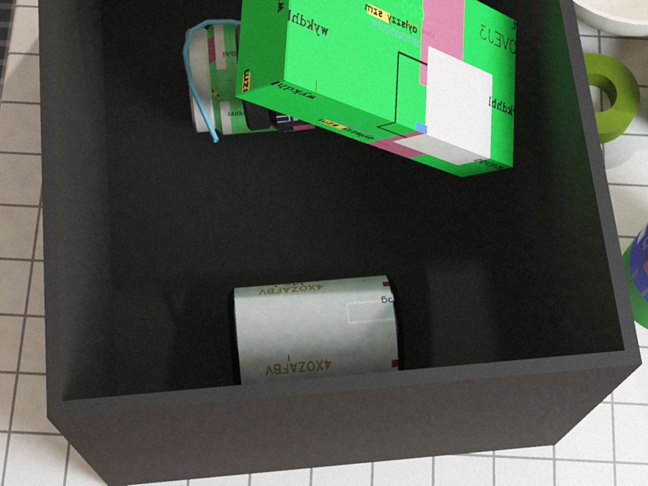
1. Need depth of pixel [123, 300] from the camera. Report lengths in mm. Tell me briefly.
Approximately 852 mm.
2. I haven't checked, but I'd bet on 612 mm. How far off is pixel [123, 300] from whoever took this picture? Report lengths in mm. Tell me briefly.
Depth: 852 mm.
